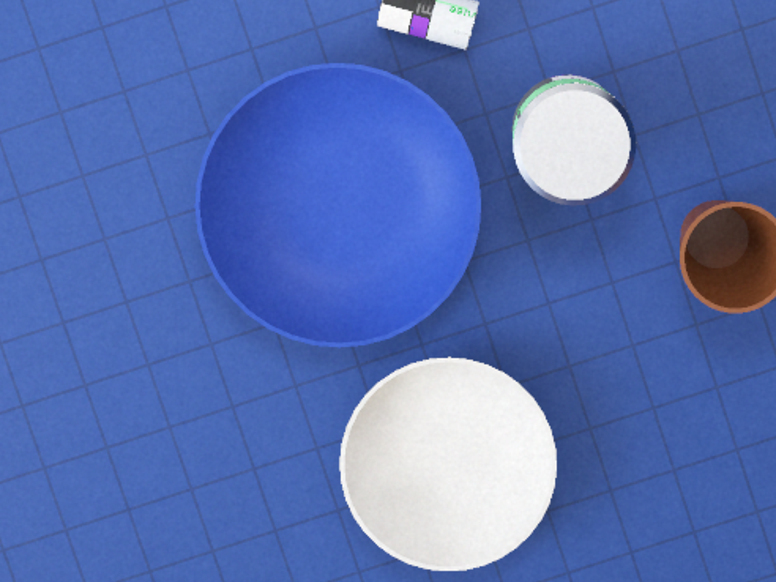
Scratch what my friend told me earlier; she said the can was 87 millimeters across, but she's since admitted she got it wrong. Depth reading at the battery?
969 millimeters or so.
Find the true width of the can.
I'd estimate 73 millimeters.
